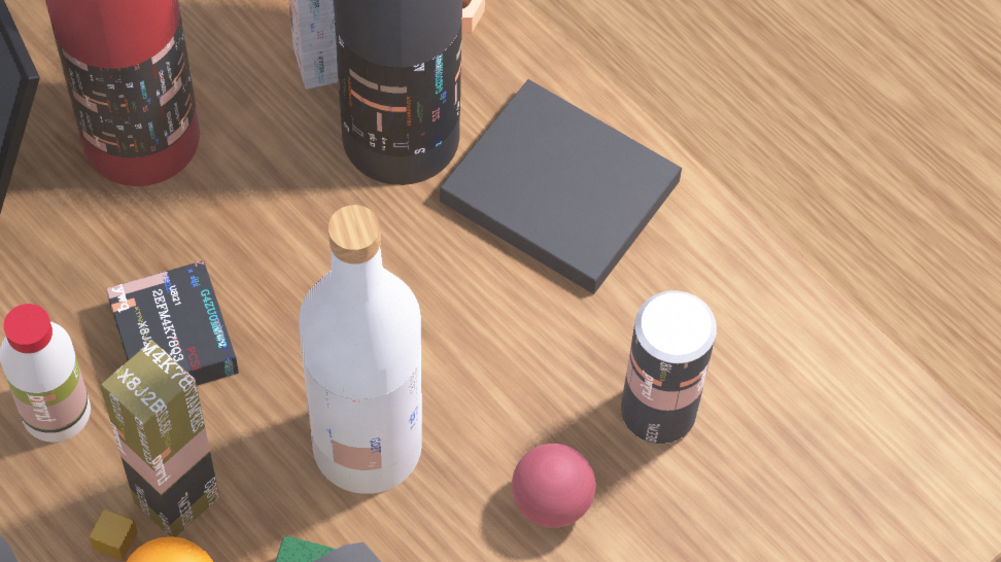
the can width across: 0.05 metres.
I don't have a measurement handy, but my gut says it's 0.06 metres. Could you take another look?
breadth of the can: 0.05 metres.
